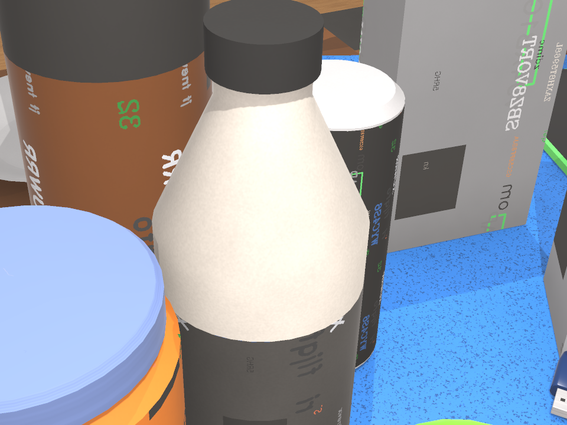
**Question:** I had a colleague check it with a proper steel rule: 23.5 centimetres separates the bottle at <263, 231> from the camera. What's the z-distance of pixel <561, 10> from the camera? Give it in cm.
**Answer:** approx. 43.6 centimetres

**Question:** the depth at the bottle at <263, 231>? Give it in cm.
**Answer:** 23.5 centimetres

